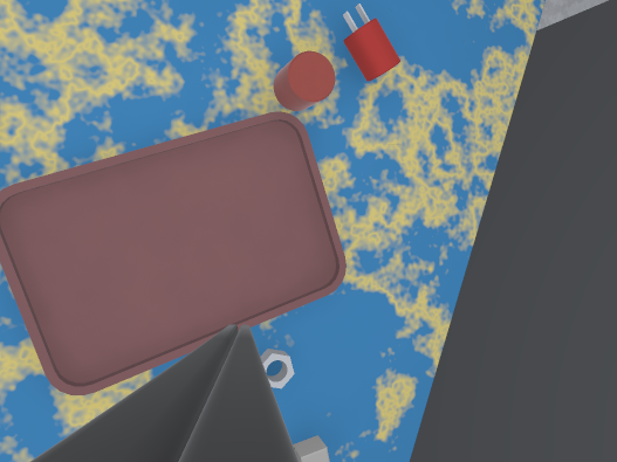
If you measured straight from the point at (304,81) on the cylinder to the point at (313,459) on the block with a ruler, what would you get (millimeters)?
288 mm
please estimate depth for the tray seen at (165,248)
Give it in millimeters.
354 mm
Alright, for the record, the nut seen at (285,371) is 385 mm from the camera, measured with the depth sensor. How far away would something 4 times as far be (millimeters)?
1540 mm
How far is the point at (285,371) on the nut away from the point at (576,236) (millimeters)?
487 mm
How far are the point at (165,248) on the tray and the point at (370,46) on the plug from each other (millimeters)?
218 mm
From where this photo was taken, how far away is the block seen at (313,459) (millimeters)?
383 mm
